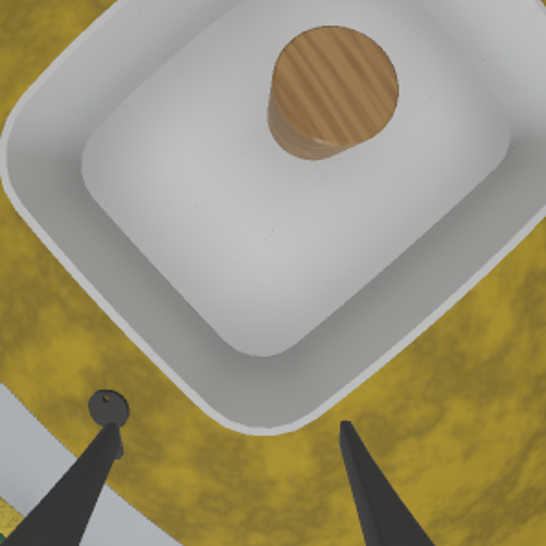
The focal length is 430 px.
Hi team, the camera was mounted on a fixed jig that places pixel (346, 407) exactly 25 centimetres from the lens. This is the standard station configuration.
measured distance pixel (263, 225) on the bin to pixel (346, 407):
12.1 centimetres.
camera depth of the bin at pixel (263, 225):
22.4 centimetres.
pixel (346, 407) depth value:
25 centimetres.
